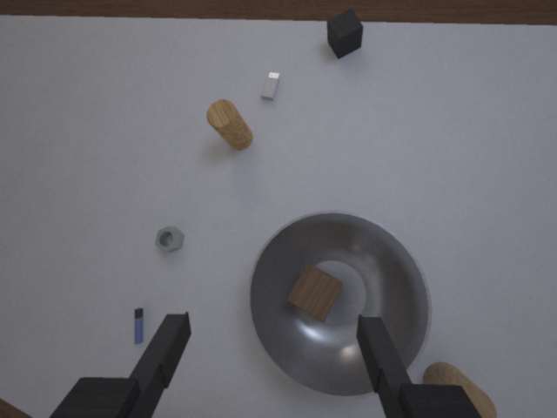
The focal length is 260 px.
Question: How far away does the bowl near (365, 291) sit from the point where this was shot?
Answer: 29.6 centimetres

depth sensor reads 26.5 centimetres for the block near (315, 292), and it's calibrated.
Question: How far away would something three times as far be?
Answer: 79.5 centimetres

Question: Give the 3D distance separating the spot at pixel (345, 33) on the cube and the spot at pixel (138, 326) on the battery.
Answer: 46.9 centimetres

